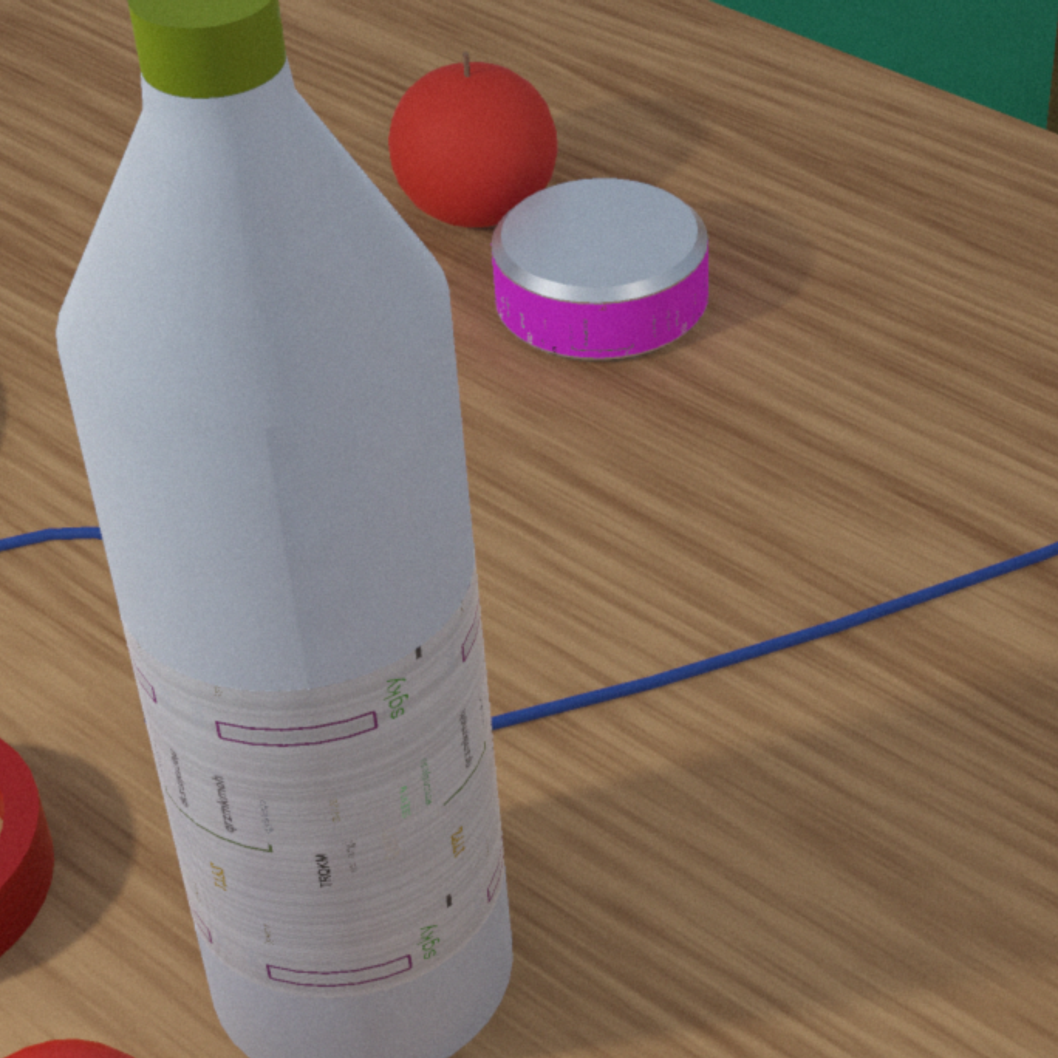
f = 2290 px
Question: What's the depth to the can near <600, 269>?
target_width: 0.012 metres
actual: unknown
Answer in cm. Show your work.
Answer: Actual size ≈ 8.2 cm
Endpoints: (494, 269), (707, 269)
Size in the image = 707 − 494 = 213 px
Depth = focal length × actual size ÷ size in the image = 2290 × 8.2 ÷ 213 = 88.2 cm
